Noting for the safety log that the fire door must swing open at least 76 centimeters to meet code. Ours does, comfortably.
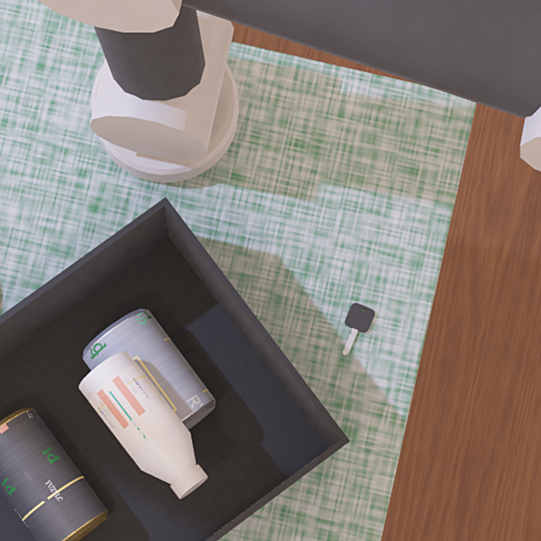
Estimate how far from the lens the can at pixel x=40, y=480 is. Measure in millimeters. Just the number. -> 1106
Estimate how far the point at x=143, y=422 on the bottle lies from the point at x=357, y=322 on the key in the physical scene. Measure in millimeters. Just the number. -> 251
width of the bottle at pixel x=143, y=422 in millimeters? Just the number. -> 51
